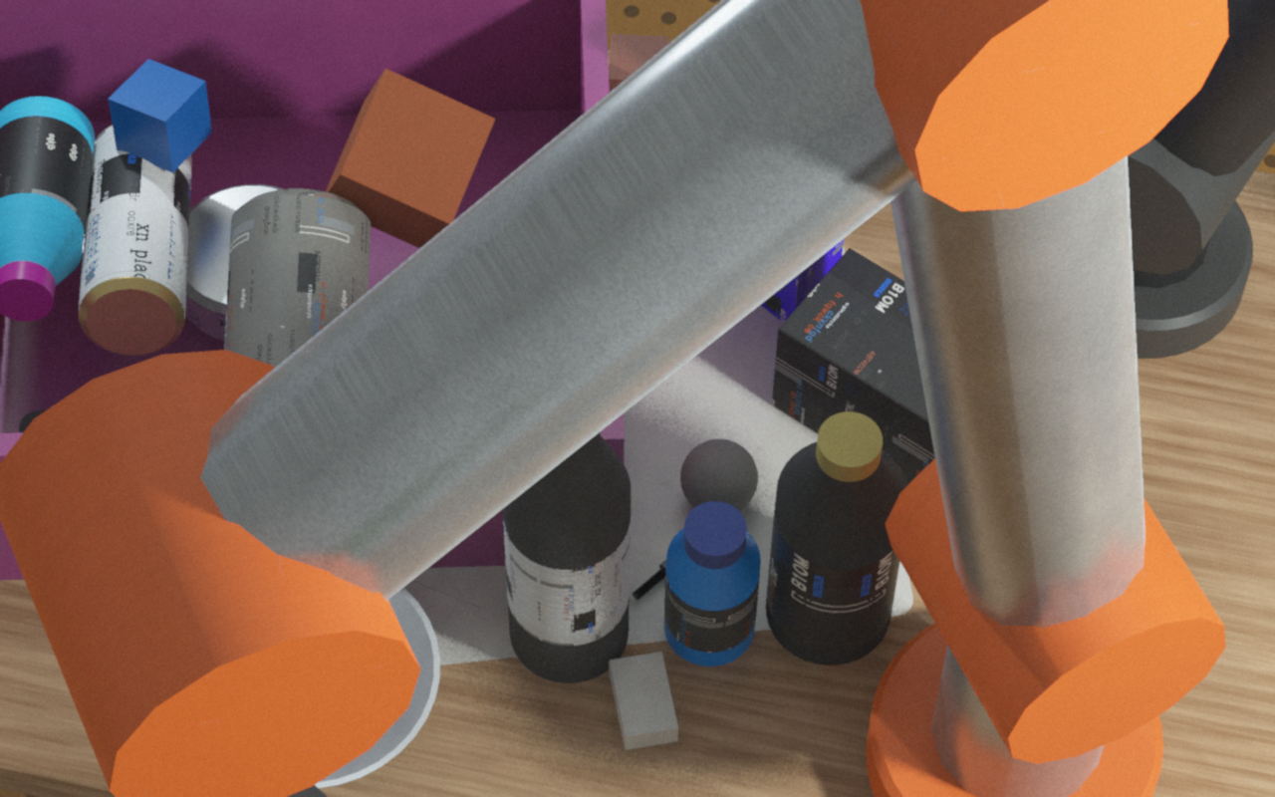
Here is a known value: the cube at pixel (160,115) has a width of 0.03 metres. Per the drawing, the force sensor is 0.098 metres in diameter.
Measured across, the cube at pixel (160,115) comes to 0.03 metres.
